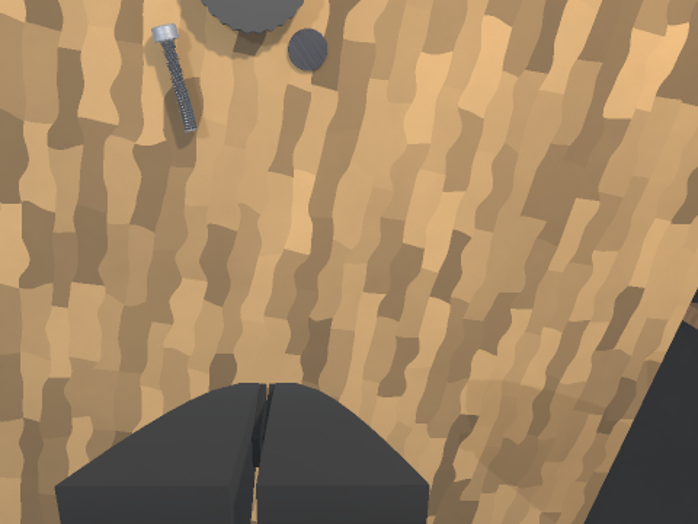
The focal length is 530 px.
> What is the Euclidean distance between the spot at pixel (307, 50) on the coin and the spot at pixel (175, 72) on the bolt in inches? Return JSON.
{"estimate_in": 2.7}
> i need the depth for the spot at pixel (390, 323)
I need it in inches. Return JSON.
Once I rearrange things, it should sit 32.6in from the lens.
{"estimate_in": 13.7}
